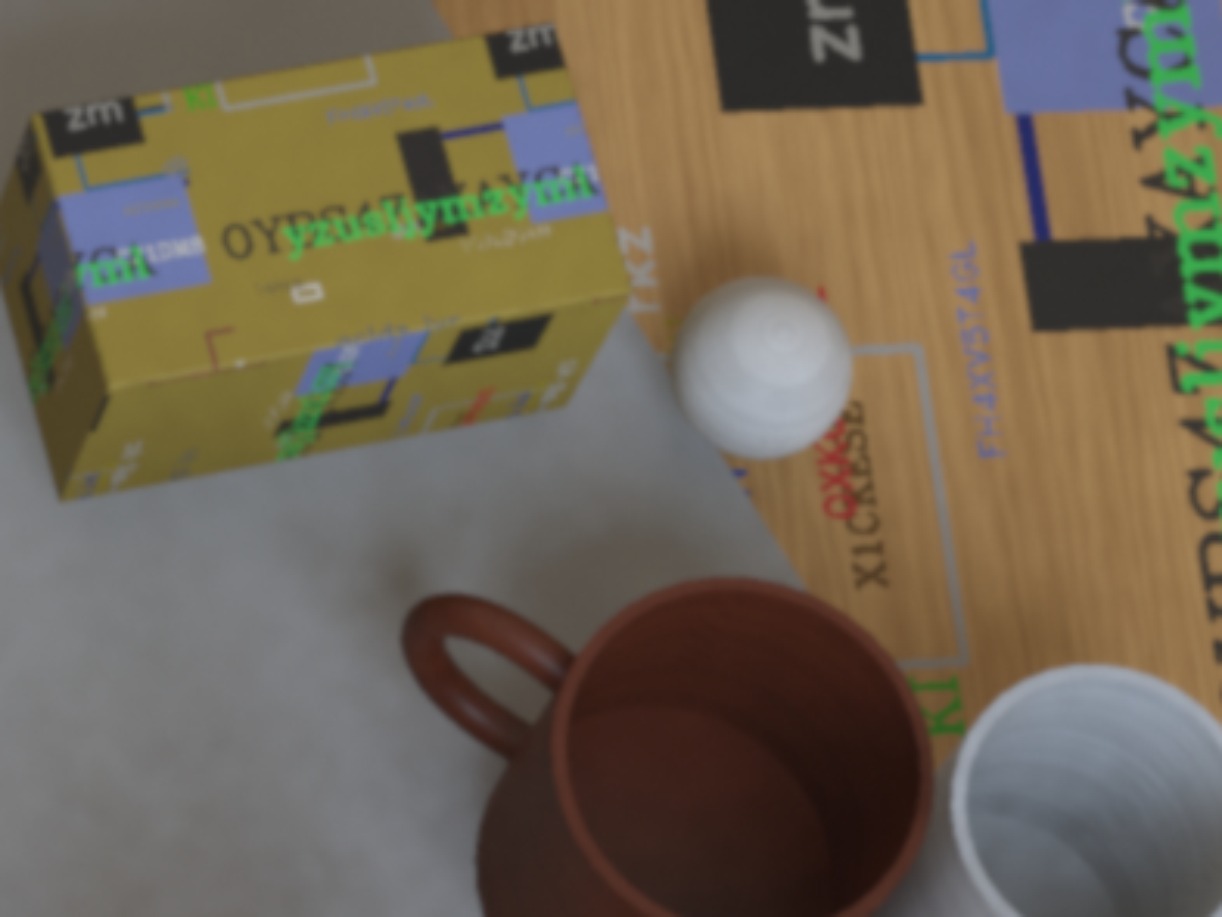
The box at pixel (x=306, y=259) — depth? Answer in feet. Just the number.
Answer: 5.3
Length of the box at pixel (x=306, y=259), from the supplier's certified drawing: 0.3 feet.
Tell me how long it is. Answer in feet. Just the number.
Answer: 0.3
